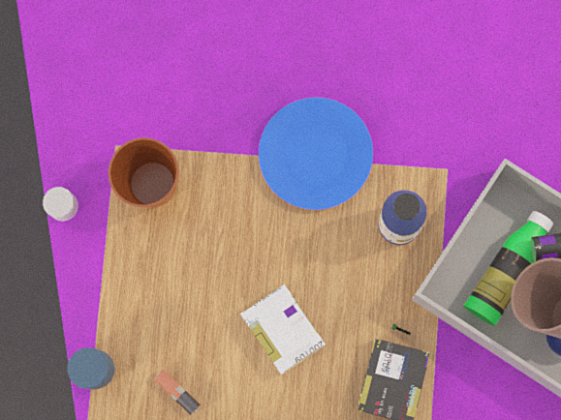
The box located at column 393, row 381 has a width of 0.07 meters.
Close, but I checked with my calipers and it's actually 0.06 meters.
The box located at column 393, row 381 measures 0.06 meters across.
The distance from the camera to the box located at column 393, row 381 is 1.36 meters.
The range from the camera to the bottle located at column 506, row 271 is 1.35 meters.
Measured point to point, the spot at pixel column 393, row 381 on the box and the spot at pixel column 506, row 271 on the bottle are 0.17 meters apart.
